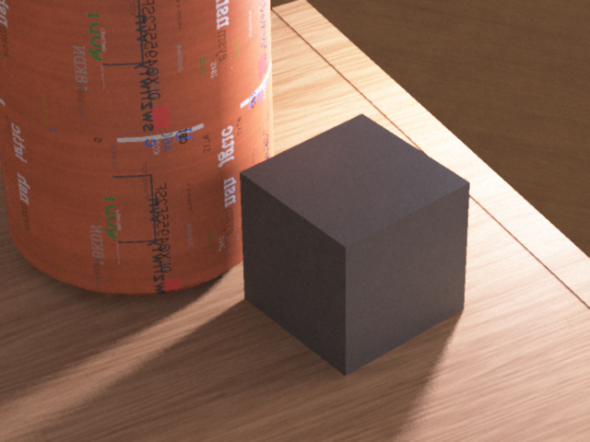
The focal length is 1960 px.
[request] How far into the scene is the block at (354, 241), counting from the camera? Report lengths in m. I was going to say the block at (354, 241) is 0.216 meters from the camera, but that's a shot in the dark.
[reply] 0.568
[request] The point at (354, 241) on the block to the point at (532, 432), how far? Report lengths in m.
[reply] 0.077
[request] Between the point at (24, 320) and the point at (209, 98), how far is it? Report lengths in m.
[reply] 0.097
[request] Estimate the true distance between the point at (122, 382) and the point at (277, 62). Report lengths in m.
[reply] 0.187
